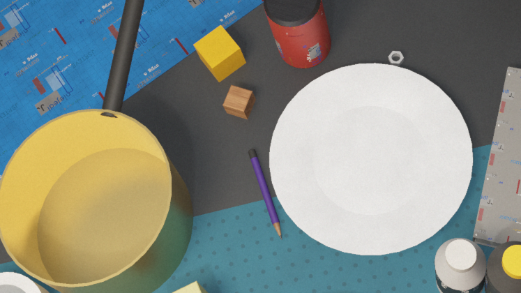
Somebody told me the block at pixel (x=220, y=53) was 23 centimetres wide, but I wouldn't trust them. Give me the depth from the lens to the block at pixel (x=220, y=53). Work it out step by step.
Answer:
Real span: about 4.4 cm
Edge pixels: (205, 64), (234, 42)
Span in the image = sqrt((234 - 205)^2 + (64 - 42)^2) = 36 px
Focal length: about 1000 px
Depth = focal length * real span / span in the image = 1000 * 4.4 / 36 = 122.2 cm
